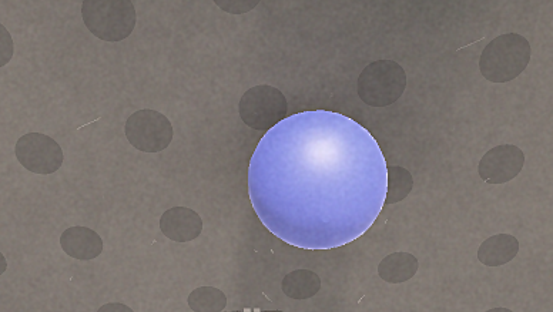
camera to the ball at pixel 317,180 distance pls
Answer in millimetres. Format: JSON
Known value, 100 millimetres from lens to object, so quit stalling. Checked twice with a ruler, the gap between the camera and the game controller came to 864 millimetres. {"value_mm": 100}
